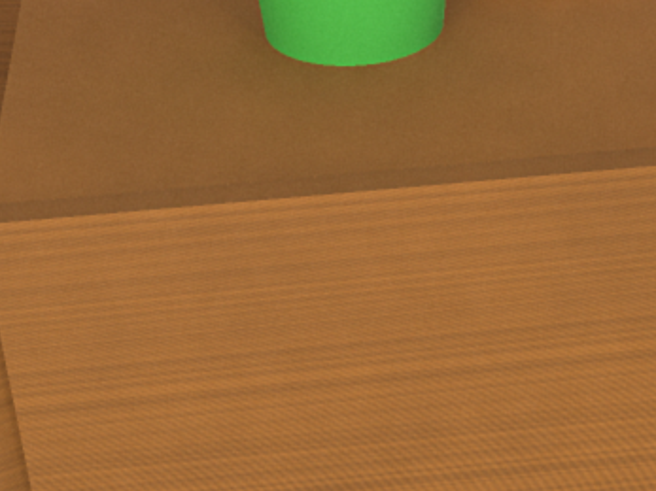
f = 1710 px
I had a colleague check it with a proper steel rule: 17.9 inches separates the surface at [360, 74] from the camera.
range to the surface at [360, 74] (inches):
17.9
